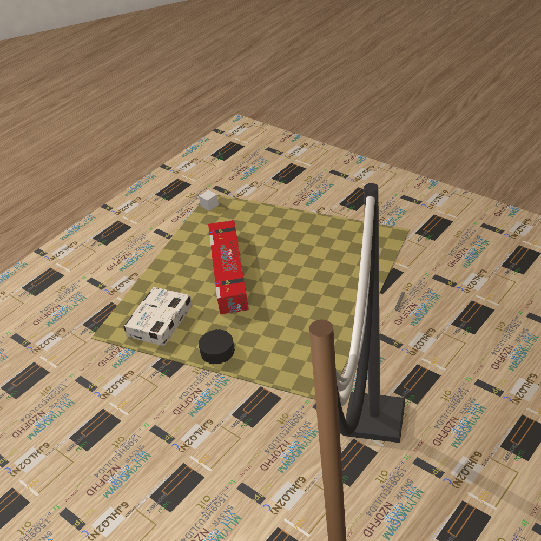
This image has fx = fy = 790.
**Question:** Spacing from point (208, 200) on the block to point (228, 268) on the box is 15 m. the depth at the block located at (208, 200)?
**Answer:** Around 1.45 m.

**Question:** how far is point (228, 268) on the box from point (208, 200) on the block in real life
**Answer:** That 15 m doesn't fit this picture. I'd estimate 0.219 m.

